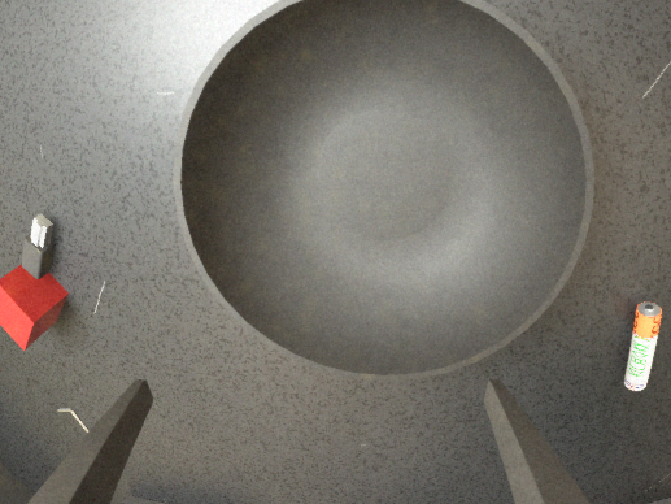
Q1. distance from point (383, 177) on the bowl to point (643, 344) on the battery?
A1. Straight line: 15.5 cm.

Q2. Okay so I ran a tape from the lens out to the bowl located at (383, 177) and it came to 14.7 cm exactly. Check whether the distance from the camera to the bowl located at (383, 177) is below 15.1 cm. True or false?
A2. True

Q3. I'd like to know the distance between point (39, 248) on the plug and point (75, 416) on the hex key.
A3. I get 15.7 cm.

